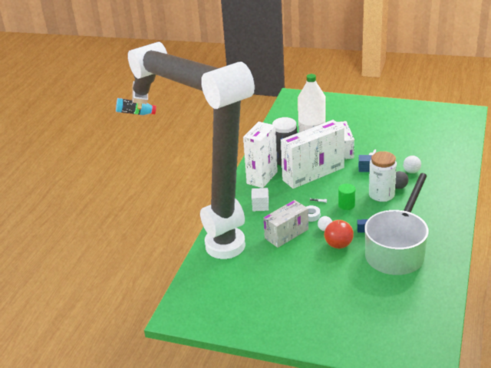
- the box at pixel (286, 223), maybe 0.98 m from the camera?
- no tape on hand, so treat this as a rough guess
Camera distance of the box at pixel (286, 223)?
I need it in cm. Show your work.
Real span ≈ 9.7 cm
Edge pixels: (278, 209), (294, 237)
Span in the image = √((294 - 278)² + (237 - 209)²) = 32 px
Focal length ≈ 750 px
Distance = focal length · real span / span in the image = 750 · 9.7 / 32 = 227.3 cm
